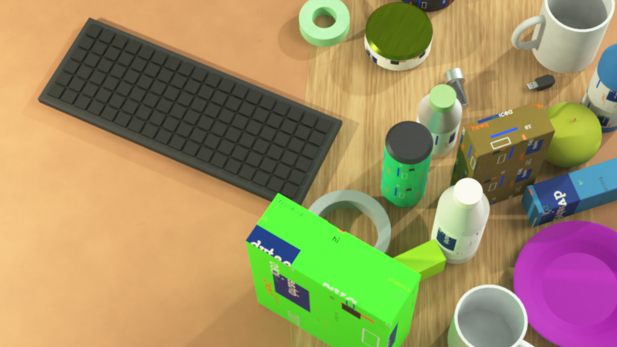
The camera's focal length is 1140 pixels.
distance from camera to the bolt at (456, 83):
140.6 cm.
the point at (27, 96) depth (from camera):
143.3 cm.
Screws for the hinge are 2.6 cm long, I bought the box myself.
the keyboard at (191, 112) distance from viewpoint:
139.9 cm.
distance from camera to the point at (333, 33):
143.9 cm.
